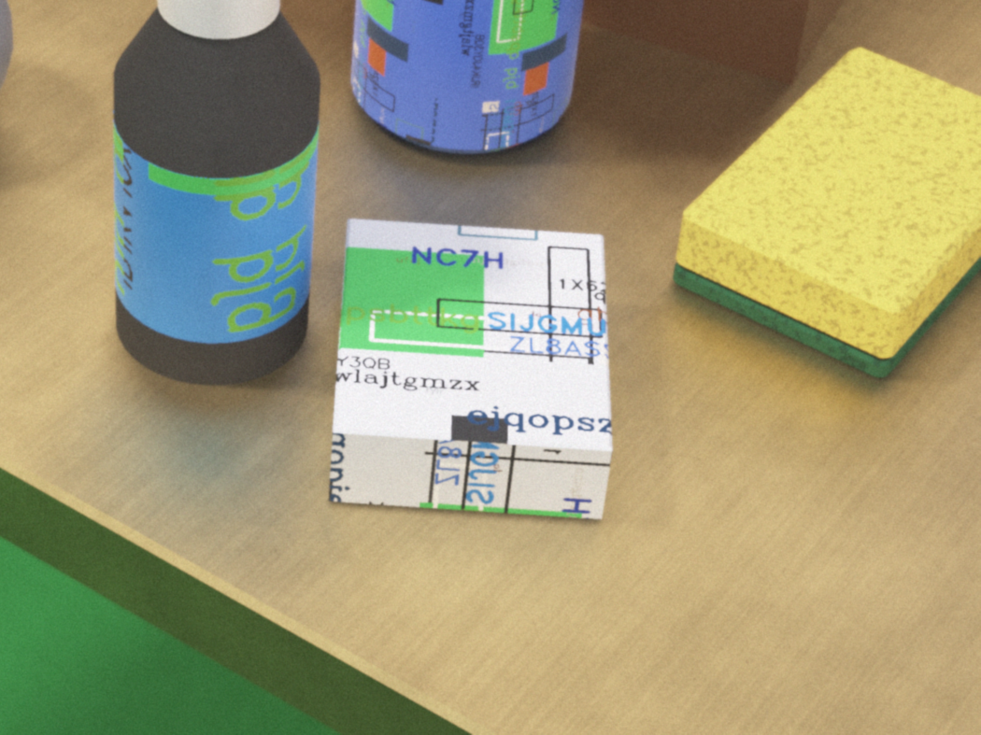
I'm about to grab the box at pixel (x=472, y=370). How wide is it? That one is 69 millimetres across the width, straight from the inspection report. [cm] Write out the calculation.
True size ≈ 6.9 cm (your figure)
Answer: 6.9 cm
